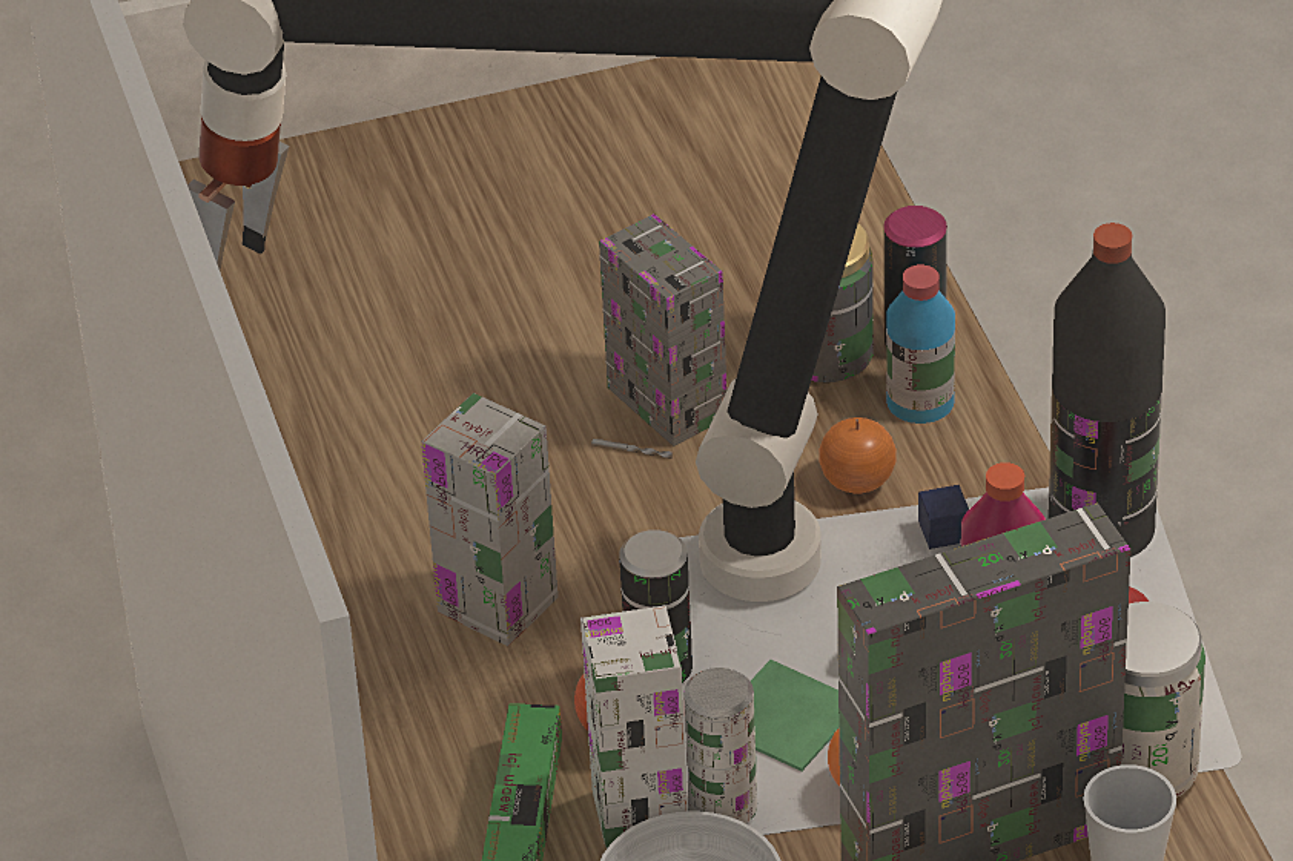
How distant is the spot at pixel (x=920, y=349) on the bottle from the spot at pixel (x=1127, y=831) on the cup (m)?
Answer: approx. 0.57 m
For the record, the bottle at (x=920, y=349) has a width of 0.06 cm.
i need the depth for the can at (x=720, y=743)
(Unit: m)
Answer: approx. 3.61 m
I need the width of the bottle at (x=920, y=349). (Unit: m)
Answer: Roughly 0.06 m. The 0.06 cm figure must have the wrong number or unit.
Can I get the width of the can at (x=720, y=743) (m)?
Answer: approx. 0.05 m
